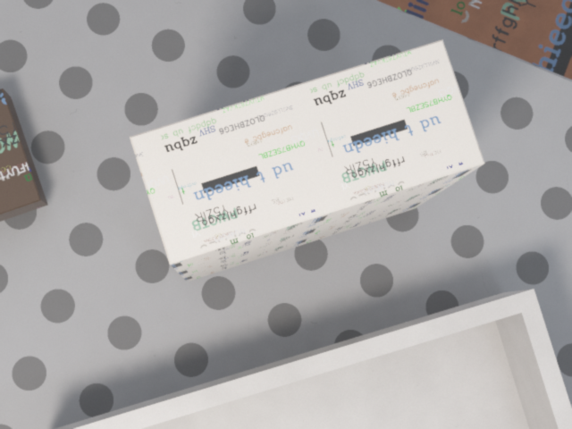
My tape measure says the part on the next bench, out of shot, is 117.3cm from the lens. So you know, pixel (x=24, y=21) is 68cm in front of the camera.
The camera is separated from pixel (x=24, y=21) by 68cm.
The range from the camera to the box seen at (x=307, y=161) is 48.7cm.
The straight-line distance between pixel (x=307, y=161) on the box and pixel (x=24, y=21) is 27cm.
